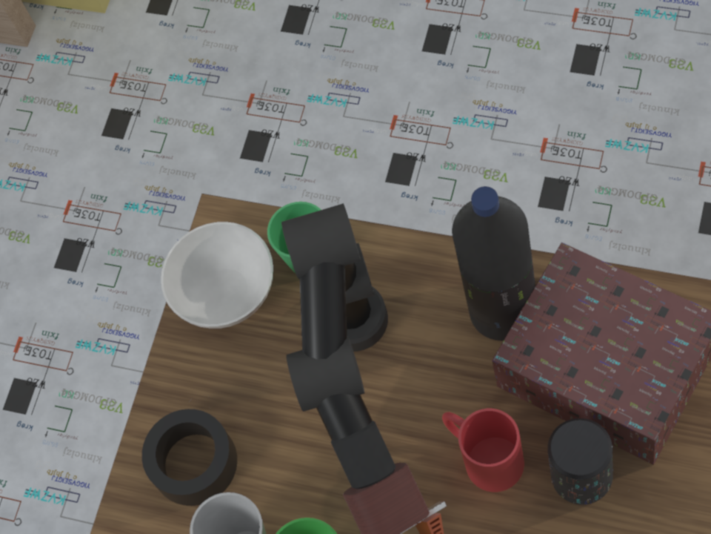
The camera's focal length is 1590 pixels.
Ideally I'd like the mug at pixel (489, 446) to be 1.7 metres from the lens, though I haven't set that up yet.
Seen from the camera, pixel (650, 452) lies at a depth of 1.9 metres.
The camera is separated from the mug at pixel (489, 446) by 2 metres.
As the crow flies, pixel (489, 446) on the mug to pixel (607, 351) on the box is 0.2 metres.
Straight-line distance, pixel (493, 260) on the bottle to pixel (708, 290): 0.4 metres.
